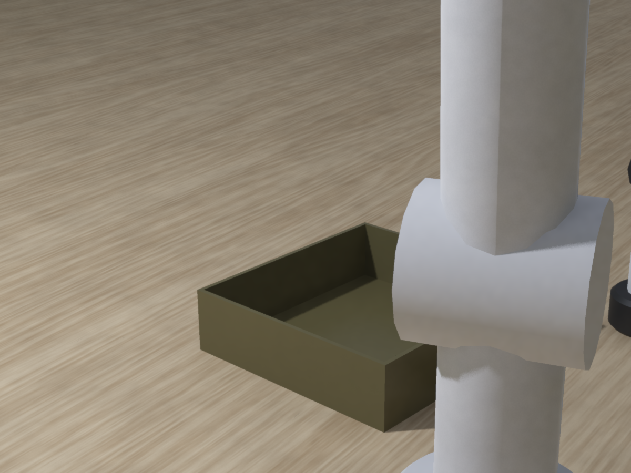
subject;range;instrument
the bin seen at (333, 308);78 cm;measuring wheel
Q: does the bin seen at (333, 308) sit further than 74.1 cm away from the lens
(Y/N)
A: Y
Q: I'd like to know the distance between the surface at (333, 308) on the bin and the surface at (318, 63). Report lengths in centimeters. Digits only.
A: 79.6
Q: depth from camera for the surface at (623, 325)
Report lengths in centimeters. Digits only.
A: 73.7
